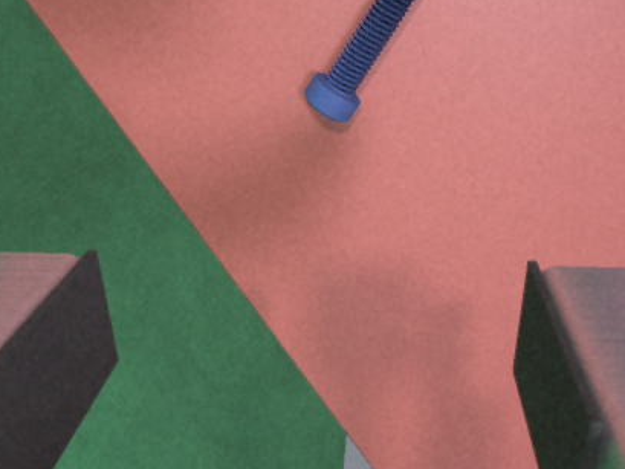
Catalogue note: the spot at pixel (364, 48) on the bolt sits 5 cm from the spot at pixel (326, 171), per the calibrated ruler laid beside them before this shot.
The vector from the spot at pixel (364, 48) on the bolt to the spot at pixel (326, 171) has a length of 5 cm.
